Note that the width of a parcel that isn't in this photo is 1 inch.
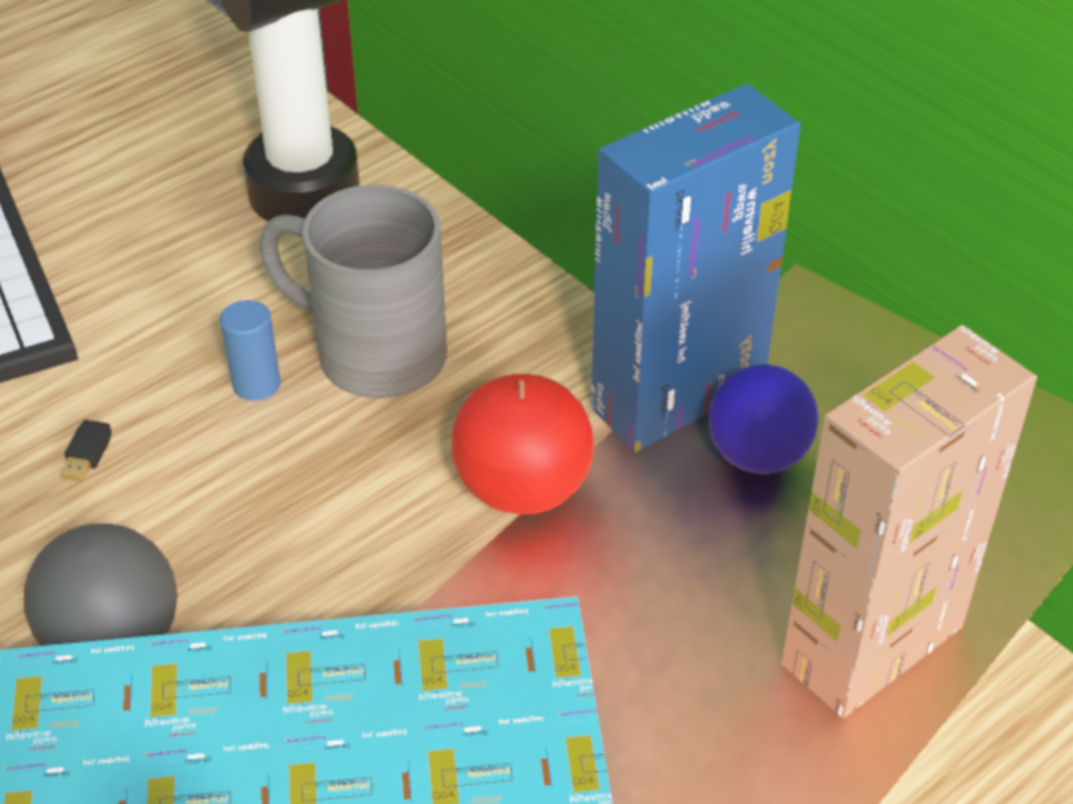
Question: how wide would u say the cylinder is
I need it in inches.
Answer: 1

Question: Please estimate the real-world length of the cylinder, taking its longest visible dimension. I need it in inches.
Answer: 2.2

